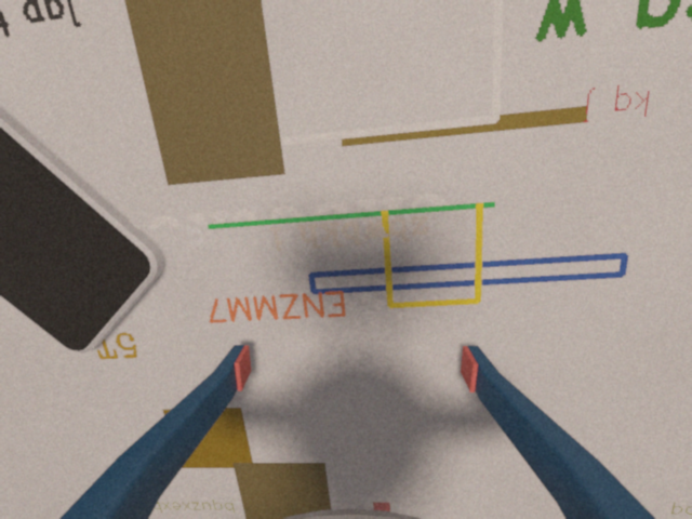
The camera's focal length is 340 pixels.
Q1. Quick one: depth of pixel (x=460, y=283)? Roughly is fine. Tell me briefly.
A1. Roughly 15 cm.

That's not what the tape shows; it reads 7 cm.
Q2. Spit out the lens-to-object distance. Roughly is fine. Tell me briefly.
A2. 7 cm from the camera.

